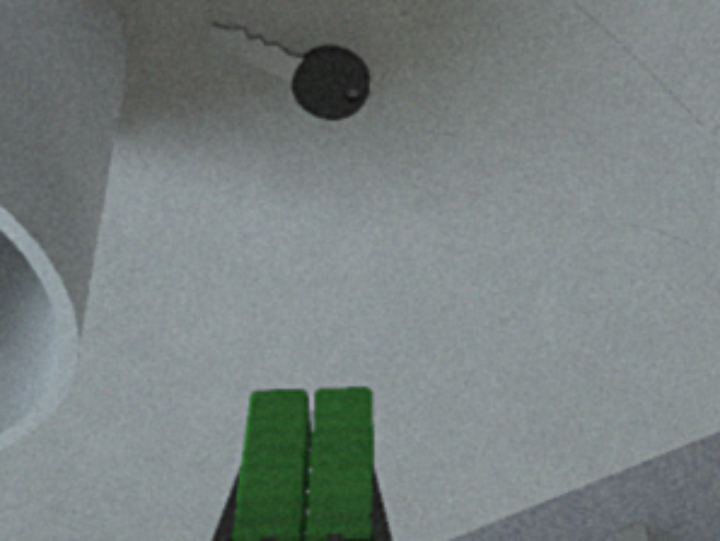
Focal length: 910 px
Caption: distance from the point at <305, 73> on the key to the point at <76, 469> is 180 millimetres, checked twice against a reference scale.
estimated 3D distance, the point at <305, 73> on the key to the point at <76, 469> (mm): 180
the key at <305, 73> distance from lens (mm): 221
